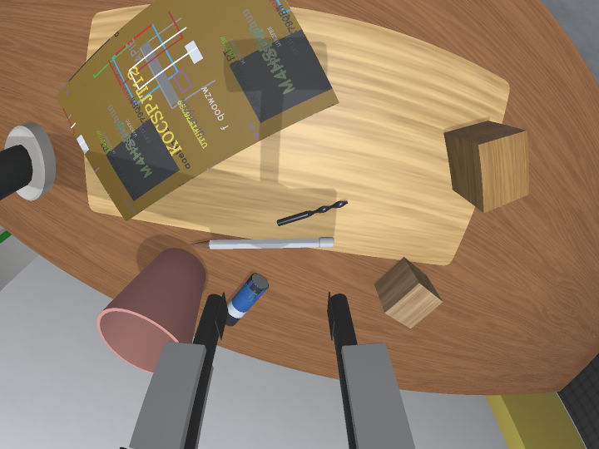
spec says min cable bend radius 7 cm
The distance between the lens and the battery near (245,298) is 26.5 cm.
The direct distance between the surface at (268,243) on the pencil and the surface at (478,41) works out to 27.5 cm.
